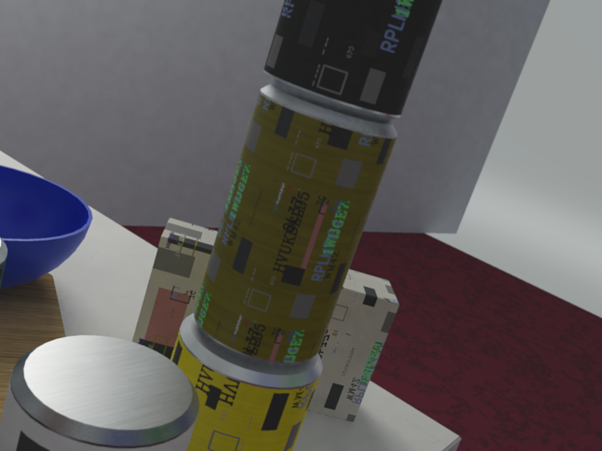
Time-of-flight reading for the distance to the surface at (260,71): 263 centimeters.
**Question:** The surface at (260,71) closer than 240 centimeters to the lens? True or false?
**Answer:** False

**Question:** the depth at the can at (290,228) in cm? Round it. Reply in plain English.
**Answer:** The camera sees the can at (290,228) at a depth of 23 centimeters.

